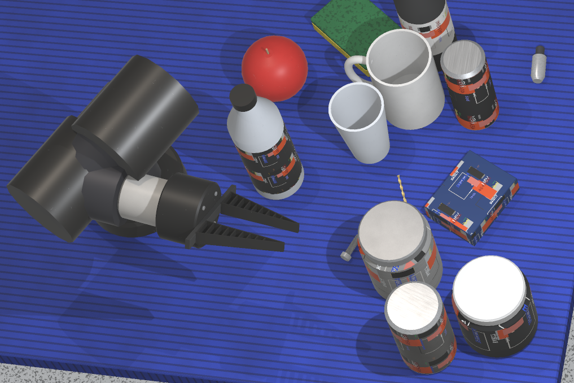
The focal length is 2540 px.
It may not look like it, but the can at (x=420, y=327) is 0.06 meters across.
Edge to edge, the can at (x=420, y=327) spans 0.06 meters.
